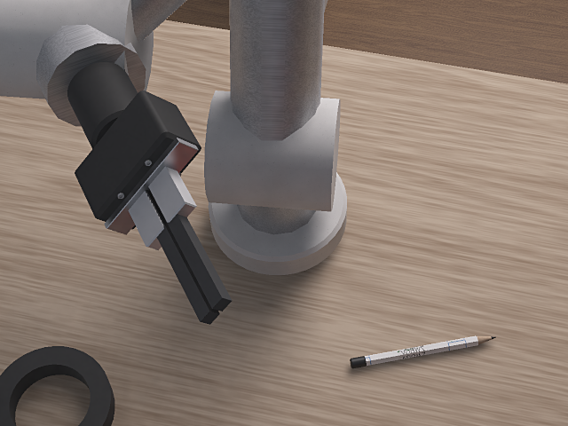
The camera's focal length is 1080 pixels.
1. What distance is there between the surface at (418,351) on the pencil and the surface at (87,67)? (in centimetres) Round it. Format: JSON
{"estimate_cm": 42}
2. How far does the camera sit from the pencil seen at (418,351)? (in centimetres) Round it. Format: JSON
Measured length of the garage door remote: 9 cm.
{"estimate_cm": 105}
